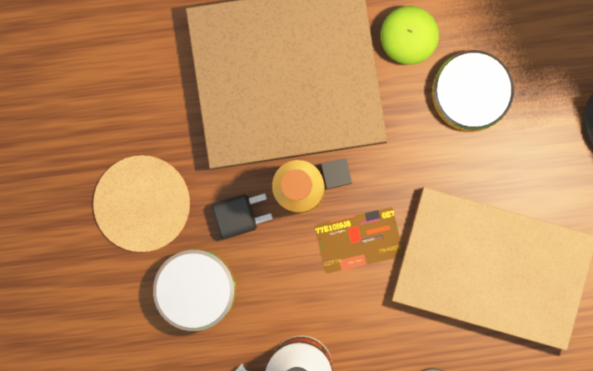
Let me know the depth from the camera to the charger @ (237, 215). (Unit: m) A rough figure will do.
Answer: 1.5
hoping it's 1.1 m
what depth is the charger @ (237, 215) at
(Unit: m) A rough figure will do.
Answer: 1.5
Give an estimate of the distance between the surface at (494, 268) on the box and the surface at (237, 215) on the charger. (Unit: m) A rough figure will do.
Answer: 0.3
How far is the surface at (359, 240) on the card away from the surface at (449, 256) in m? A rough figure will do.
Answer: 0.1
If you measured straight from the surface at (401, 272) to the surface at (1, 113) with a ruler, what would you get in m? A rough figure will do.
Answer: 0.5
